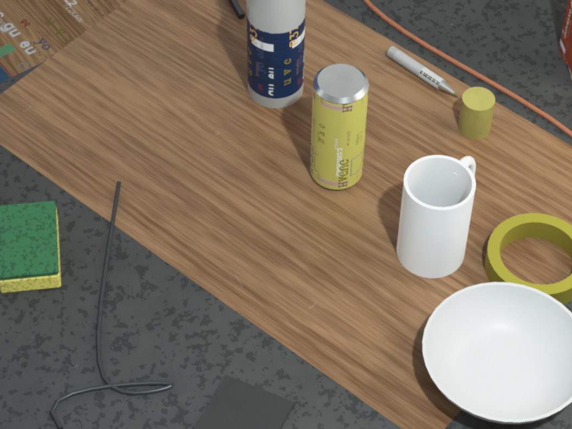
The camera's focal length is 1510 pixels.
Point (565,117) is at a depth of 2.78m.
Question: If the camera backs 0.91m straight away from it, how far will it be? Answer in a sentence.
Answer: It works out to 3.69m.

